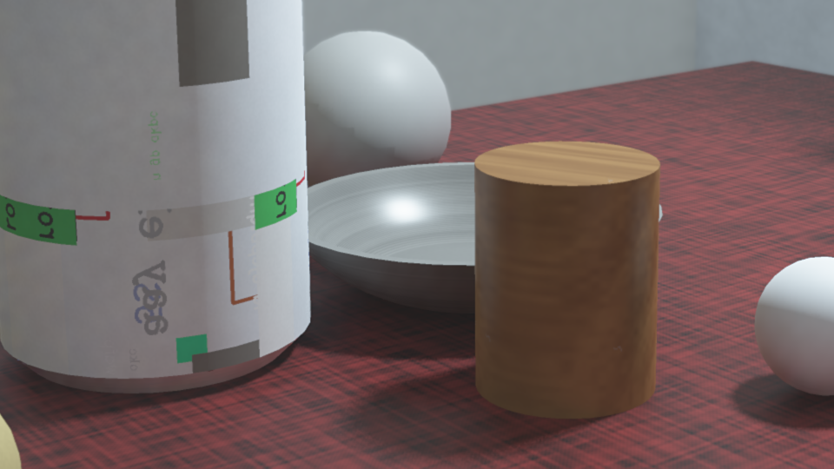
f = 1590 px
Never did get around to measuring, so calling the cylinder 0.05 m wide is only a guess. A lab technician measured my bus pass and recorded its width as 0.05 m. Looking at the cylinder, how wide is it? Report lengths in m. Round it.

0.04

